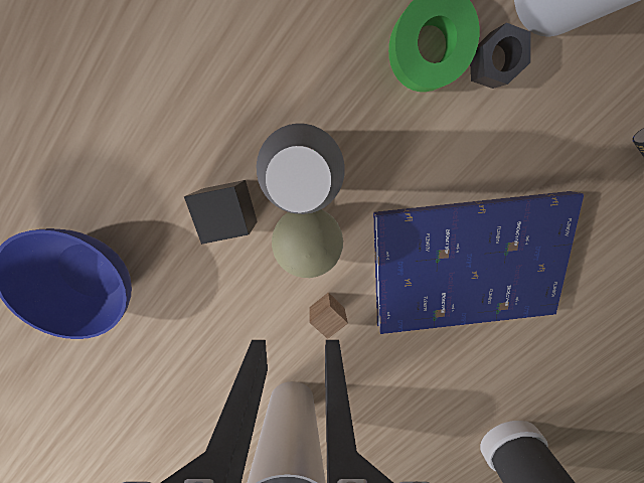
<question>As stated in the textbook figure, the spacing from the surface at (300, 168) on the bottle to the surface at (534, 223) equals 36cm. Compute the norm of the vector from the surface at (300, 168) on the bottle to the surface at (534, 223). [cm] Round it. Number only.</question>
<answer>36</answer>
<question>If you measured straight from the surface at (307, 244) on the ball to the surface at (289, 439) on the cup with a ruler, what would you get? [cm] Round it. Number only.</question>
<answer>27</answer>
